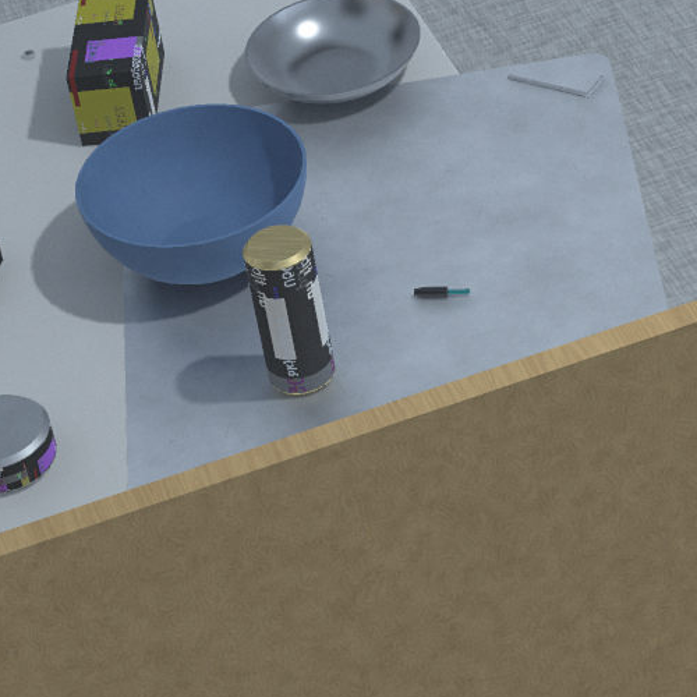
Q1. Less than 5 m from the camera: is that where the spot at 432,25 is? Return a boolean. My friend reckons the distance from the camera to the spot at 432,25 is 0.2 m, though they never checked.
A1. true

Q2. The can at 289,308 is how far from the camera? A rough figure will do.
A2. The can at 289,308 sits about 2.5 m away.

